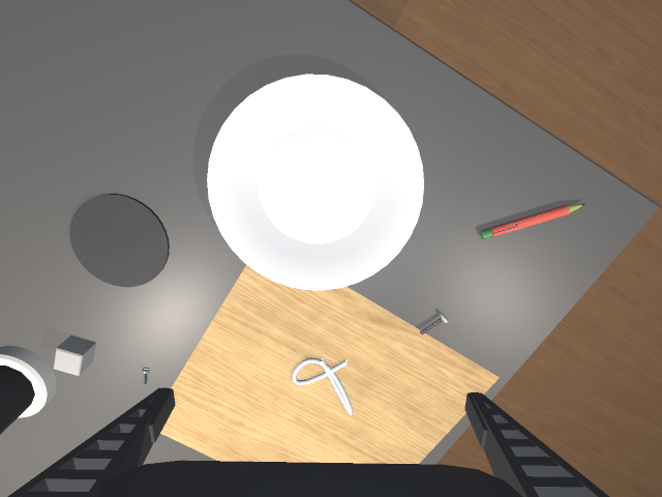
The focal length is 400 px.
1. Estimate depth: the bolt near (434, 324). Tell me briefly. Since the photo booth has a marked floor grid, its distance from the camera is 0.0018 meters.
It looks closer to 0.443 meters, so I'd double-check that 0.0018 meters.
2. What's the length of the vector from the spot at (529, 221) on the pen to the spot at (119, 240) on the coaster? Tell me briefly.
Estimated: 0.424 meters.
